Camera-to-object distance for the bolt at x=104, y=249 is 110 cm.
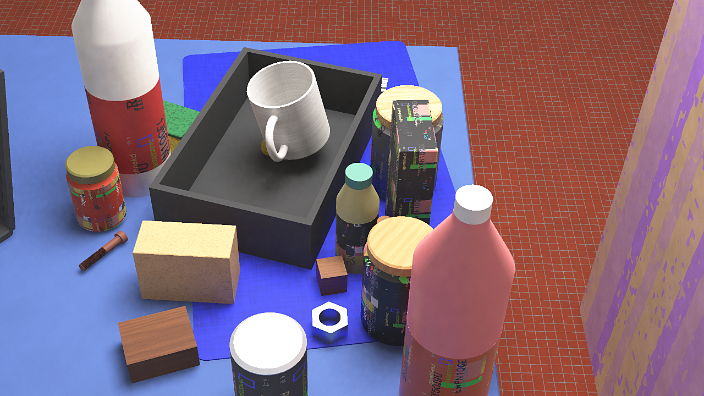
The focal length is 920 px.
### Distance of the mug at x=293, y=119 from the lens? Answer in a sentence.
Relative to the camera, the mug at x=293, y=119 sits at a depth of 114 cm.

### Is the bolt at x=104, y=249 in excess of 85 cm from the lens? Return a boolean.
True

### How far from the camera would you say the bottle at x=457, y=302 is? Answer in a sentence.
The bottle at x=457, y=302 is at a depth of 77 cm.

